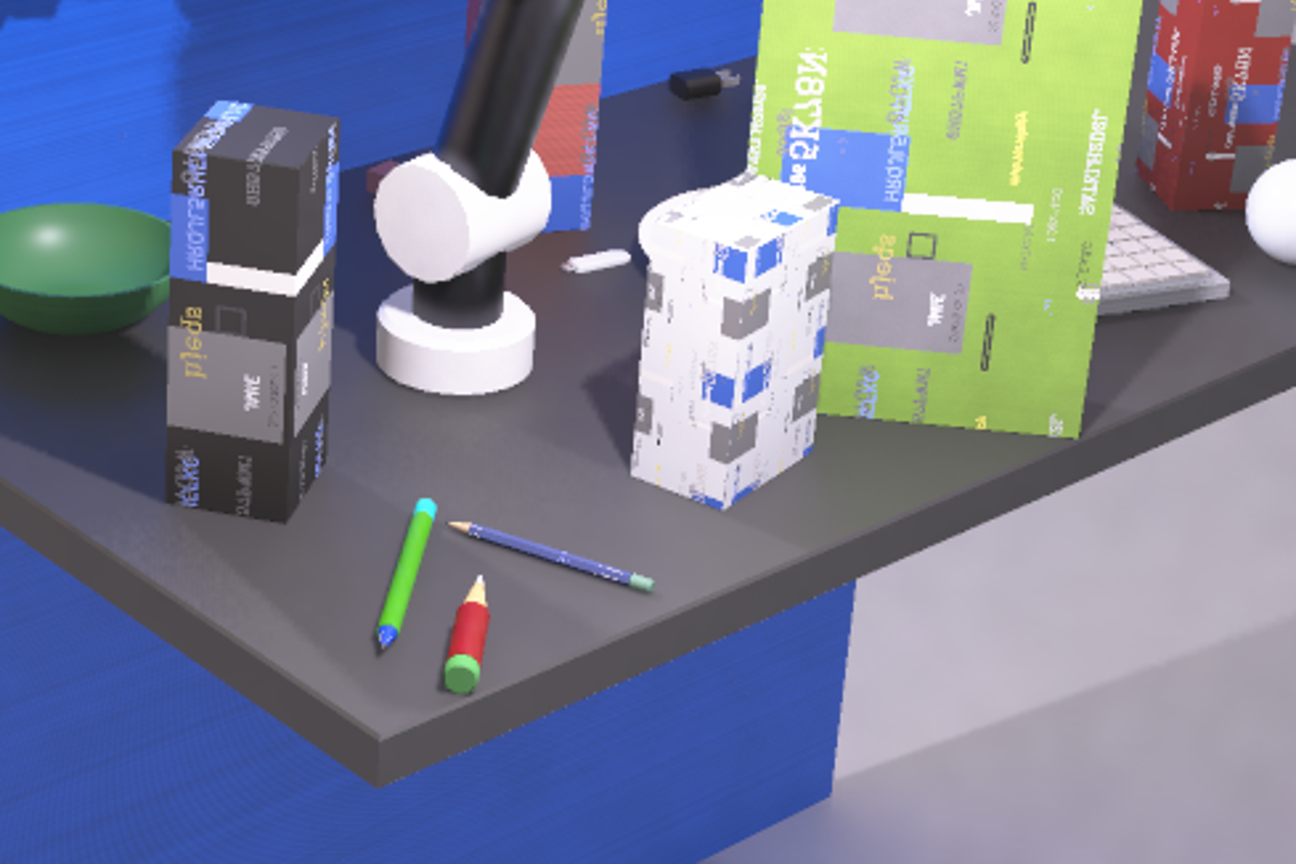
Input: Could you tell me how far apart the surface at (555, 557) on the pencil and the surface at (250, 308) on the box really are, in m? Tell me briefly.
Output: About 0.2 meters apart.
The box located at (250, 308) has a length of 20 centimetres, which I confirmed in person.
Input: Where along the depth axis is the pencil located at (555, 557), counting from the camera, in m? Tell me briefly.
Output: 1.54 meters.
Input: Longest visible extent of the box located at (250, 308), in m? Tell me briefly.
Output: 0.2 meters, going by the figure you gave.
